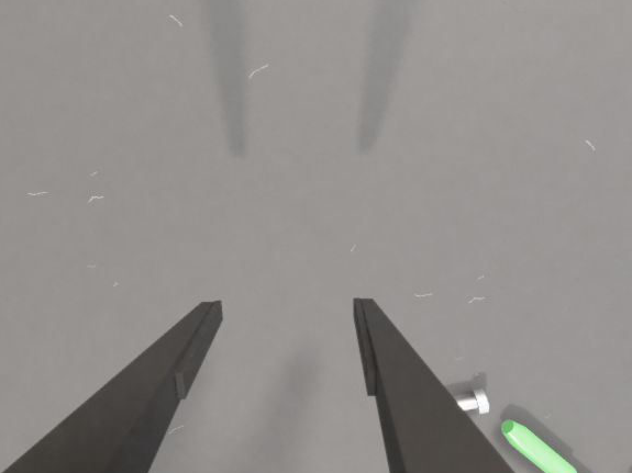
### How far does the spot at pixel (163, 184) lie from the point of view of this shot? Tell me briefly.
About 16 centimeters from the camera.

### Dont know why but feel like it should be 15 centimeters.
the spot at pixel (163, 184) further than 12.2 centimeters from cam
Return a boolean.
true

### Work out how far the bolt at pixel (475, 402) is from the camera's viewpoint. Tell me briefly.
Roughly 17.7 centimeters.

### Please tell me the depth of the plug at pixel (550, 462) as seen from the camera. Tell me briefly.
The depth is 18.2 centimeters.

